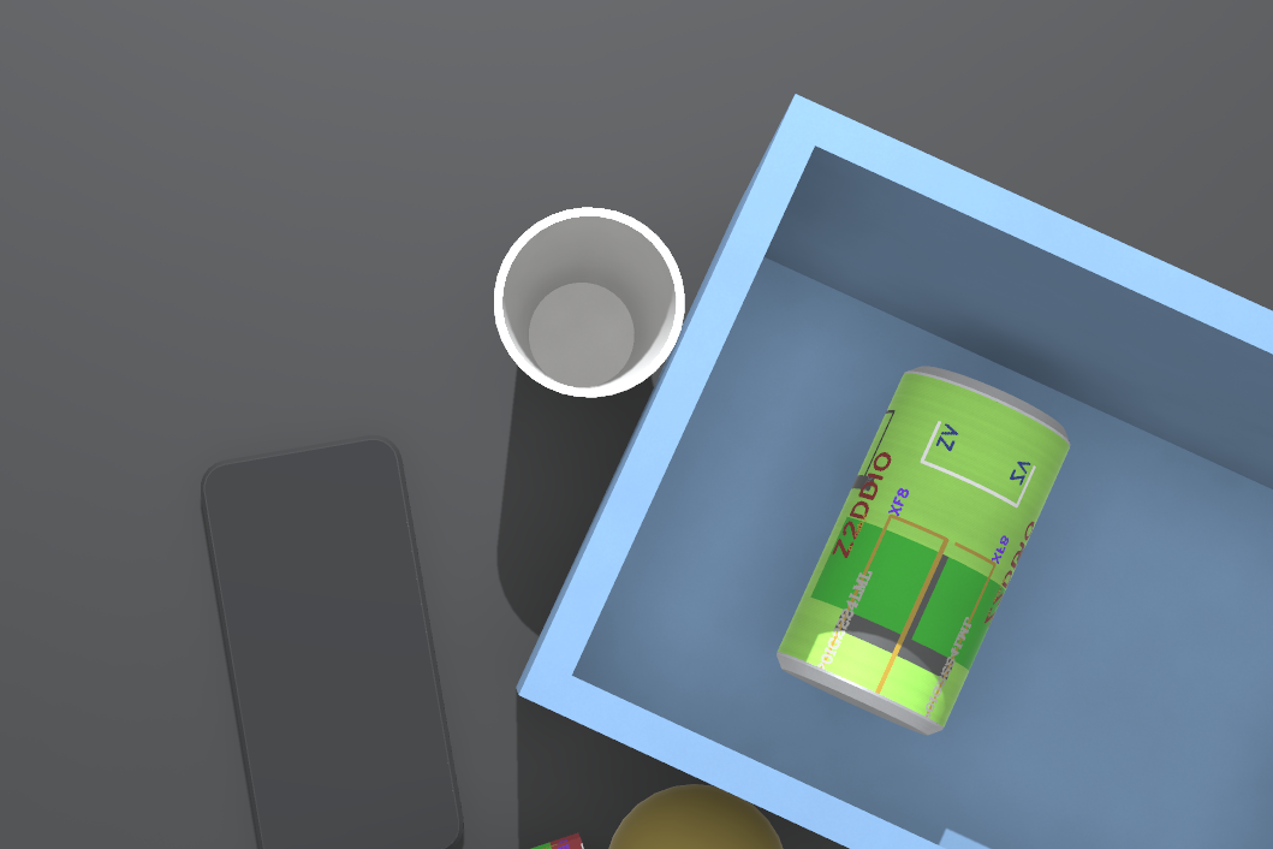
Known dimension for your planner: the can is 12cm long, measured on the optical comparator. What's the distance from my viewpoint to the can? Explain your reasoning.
Physical size ≈ 12.0 cm, as given
Endpoints: (854, 703), (997, 388)
Apparent size = √((997 - 854)² + (703 - 388)²) = 346 px
Focal length ≈ 2760 px
Depth = focal length · physical size / apparent size = 2760 · 12.0 / 346 = 95.7 cm
